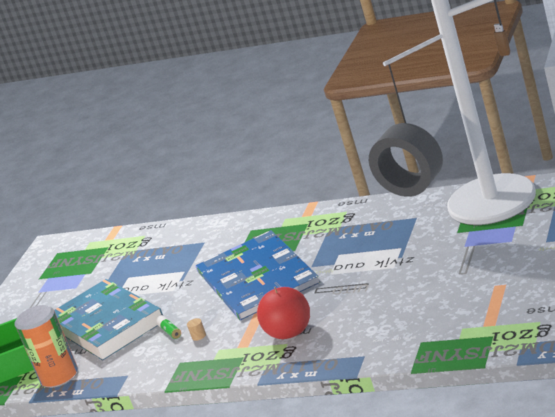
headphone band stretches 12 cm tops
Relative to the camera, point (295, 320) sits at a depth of 241 cm.
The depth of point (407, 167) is 434 cm.
